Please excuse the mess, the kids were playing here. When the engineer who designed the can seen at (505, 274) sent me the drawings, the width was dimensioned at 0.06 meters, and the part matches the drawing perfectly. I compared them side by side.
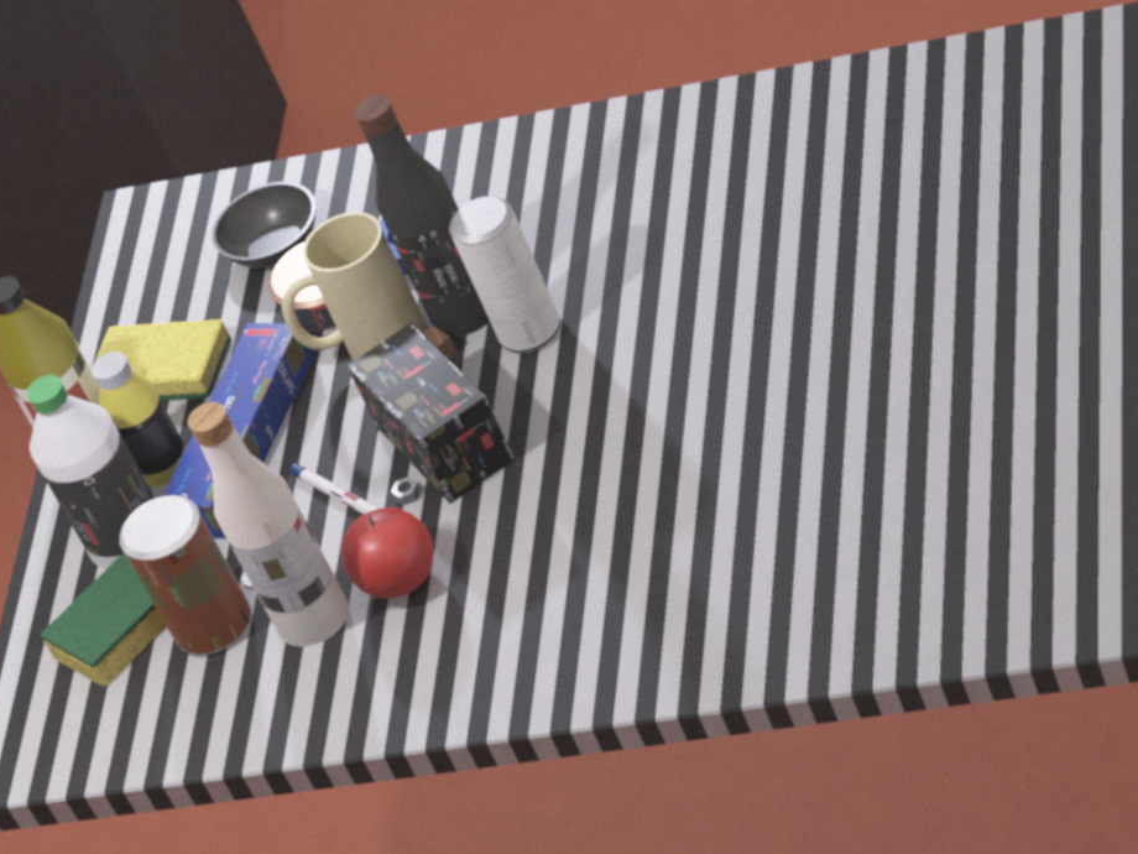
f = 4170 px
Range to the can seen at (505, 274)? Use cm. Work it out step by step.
Physical size = 6.0 cm, as given
Edges: (476, 288), (535, 261)
Size in pixels = √((535 - 476)² + (288 - 261)²) = 65 px
Distance from the camera = focal length · physical size / size in pixels = 4170 · 6.0 / 65 = 384.9 cm
